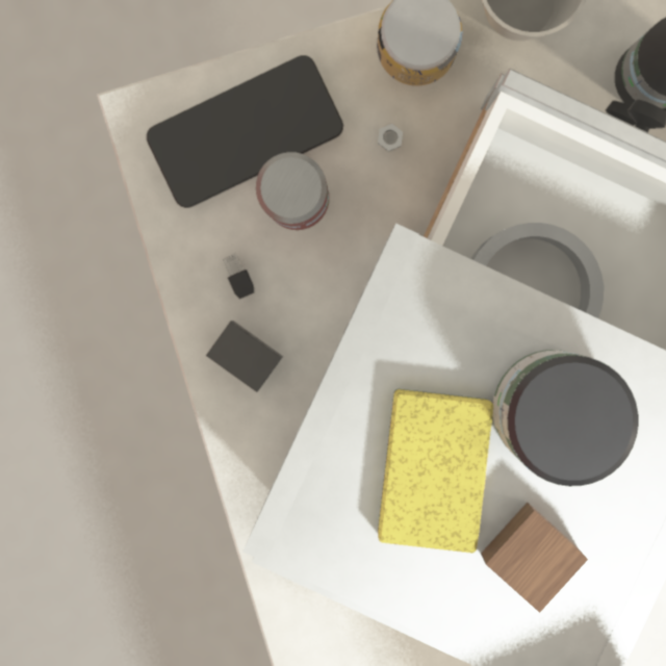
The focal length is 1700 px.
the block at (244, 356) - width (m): 0.04
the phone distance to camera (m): 1.38
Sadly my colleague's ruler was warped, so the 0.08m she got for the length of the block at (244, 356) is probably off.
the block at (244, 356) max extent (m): 0.05
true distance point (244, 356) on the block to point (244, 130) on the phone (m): 0.18
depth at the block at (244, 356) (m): 1.36
